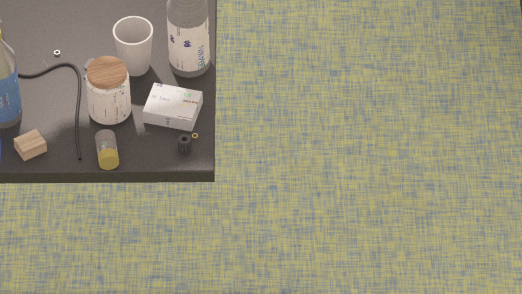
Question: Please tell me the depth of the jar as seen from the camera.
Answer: 354 cm

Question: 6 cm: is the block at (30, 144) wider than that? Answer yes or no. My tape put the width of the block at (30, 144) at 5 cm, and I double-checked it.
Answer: no

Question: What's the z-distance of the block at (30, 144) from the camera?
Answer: 376 cm

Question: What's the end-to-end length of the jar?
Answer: 12 cm

